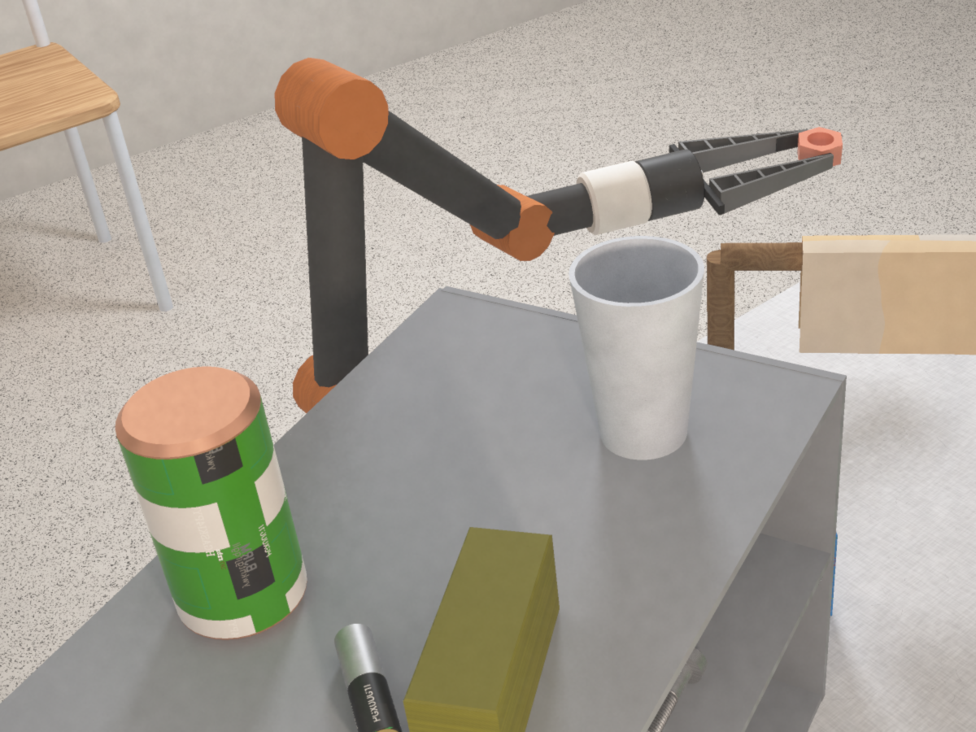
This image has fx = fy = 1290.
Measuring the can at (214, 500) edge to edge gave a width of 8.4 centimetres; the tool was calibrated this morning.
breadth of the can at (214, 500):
8.4 centimetres
